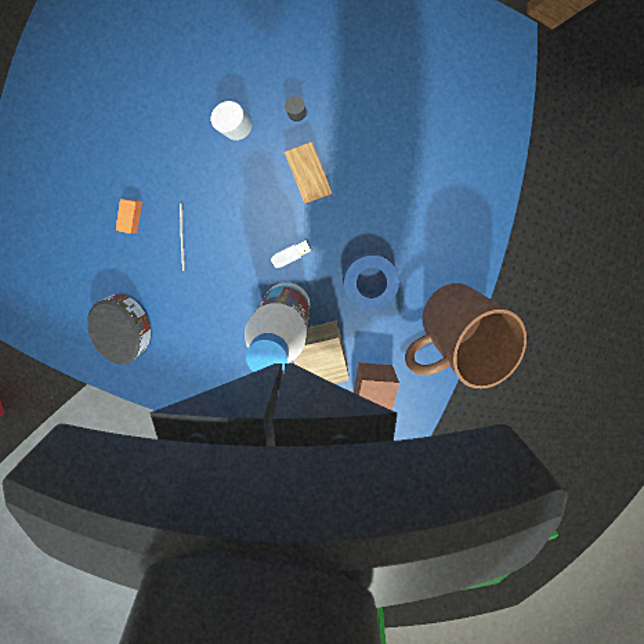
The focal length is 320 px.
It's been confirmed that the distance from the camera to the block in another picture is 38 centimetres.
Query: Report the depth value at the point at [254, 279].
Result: 33.5 centimetres
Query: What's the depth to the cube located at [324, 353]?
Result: 31 centimetres
